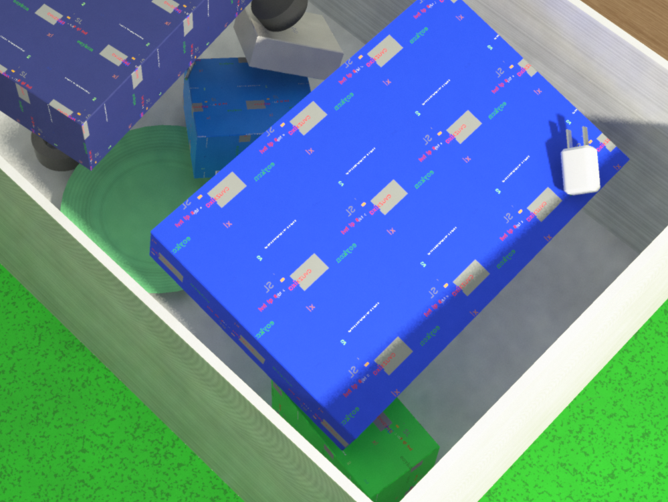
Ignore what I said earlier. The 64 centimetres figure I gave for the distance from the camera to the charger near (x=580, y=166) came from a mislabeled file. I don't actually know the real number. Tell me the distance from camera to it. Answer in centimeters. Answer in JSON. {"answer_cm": 88.7}
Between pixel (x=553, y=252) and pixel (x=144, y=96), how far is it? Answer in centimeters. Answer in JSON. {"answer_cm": 37.6}
